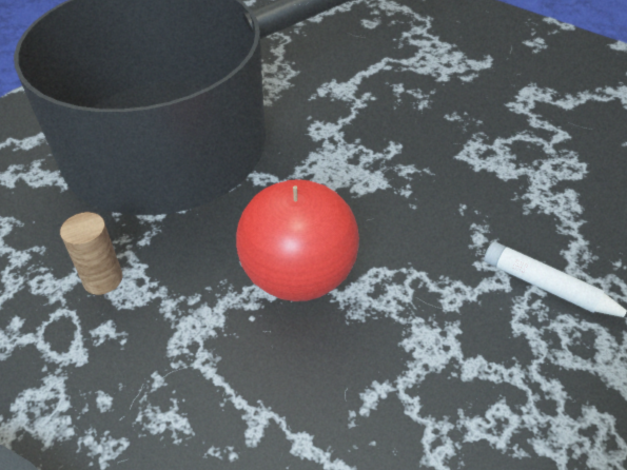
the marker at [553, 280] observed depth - 16.4 inches.
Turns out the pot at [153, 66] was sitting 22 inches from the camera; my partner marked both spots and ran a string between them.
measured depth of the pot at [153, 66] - 22 inches.
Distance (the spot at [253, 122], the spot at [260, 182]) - 1.8 inches.
